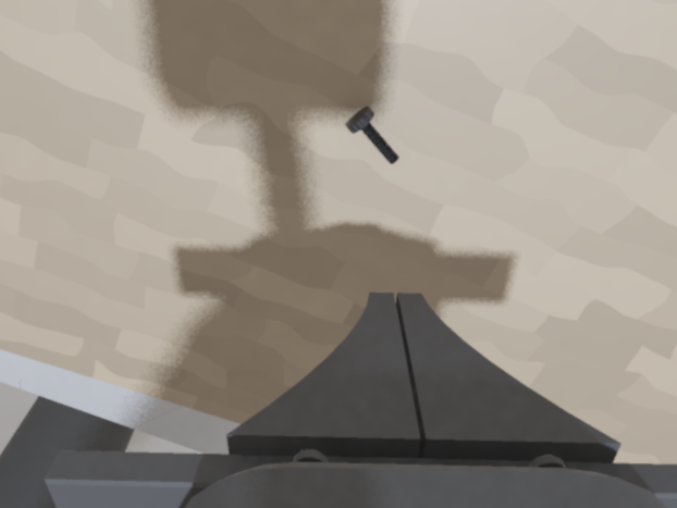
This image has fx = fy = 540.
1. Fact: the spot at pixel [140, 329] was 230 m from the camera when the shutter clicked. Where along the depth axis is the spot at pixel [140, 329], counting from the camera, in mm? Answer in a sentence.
Roughly 230 mm. The 230 m figure must have the wrong number or unit.
